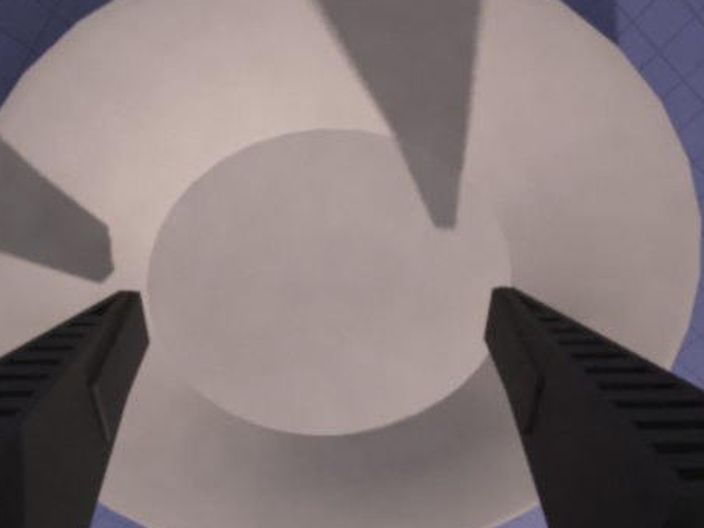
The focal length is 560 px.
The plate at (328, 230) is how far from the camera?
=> It's about 12.2cm away.
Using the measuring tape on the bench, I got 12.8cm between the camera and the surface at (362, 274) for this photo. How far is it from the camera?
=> The depth is 12.8cm.
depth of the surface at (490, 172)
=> The depth is 11.5cm.
